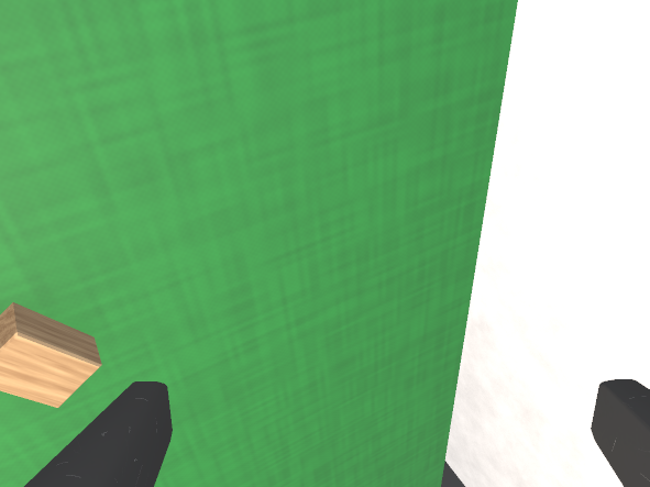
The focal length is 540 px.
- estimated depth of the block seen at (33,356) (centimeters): 19.2
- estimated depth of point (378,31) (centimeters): 21.1
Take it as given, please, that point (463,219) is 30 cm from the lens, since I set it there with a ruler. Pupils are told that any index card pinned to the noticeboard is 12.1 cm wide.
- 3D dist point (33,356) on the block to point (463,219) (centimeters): 21.8
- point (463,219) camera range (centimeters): 30
